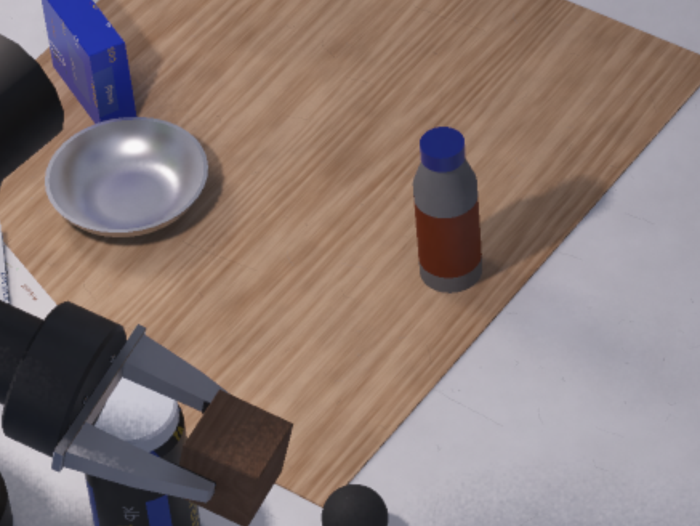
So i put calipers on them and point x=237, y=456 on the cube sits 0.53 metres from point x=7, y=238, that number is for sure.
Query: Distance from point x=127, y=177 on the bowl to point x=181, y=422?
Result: 0.31 metres
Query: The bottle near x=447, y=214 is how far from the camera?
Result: The depth is 2.08 metres.
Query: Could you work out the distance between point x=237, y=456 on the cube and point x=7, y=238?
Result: I get 0.53 metres.
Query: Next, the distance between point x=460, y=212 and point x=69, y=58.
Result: Straight line: 0.32 metres.
